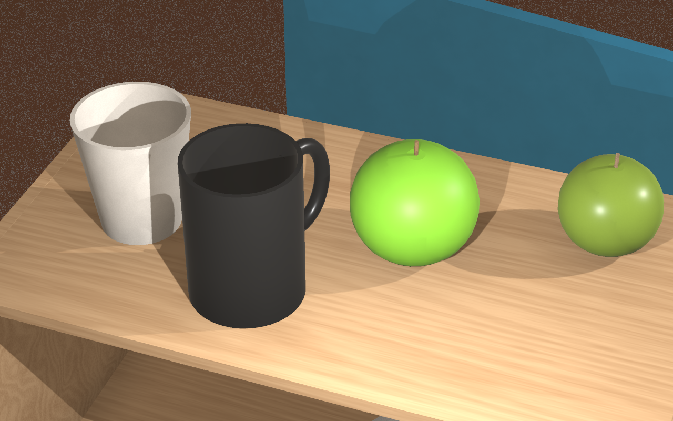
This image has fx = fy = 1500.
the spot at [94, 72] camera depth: 349 centimeters
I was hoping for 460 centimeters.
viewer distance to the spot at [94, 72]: 349 centimeters
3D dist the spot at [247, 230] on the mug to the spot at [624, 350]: 24 centimeters
